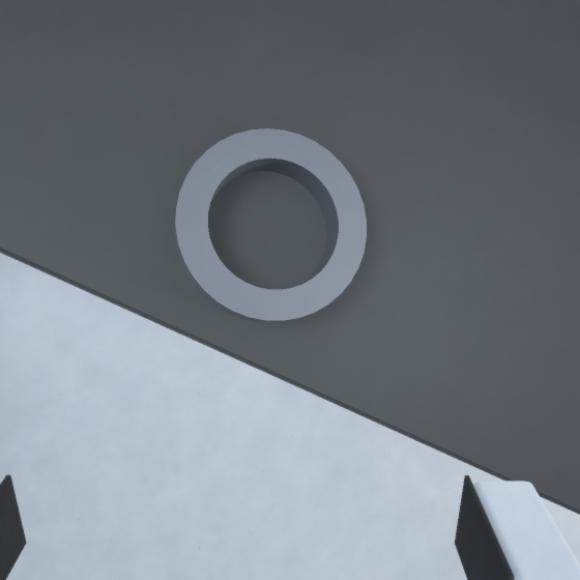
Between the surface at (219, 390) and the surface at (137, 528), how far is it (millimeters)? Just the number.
262
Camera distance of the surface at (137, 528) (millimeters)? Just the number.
916
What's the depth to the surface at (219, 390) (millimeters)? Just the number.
969
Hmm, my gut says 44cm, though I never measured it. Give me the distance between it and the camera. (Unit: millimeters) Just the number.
969
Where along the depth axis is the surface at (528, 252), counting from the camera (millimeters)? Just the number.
375
